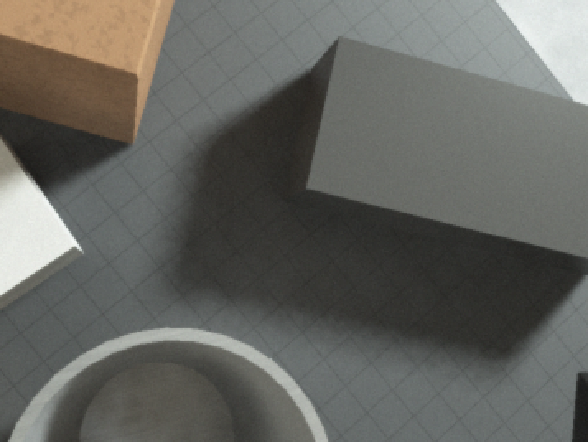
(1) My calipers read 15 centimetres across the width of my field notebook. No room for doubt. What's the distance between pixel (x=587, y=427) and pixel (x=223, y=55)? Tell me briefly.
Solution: It's about 19 centimetres.
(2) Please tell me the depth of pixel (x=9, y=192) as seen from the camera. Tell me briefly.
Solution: Approximately 22 centimetres.
